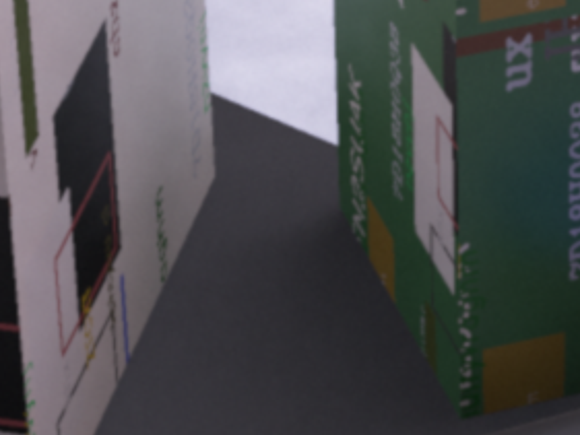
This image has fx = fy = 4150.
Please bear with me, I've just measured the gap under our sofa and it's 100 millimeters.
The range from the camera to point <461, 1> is 985 millimeters.
